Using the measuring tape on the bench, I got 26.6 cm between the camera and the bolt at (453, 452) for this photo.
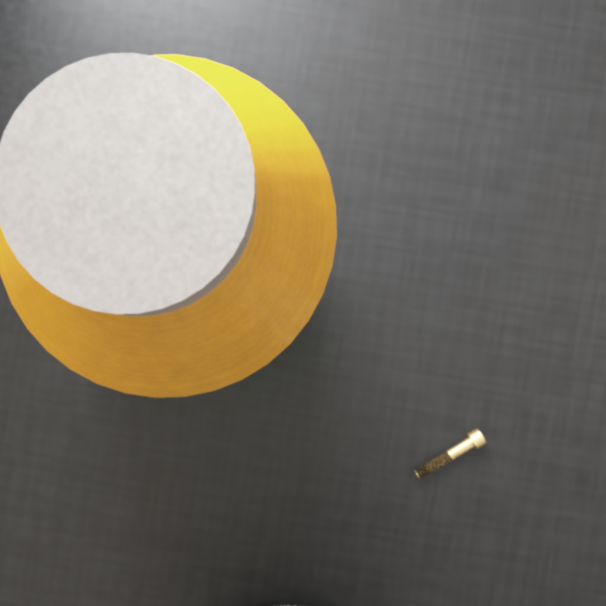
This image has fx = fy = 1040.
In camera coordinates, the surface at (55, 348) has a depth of 16.1 cm.
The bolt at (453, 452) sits 26.6 cm from the camera.
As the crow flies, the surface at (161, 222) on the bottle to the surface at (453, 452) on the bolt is 16.4 cm.
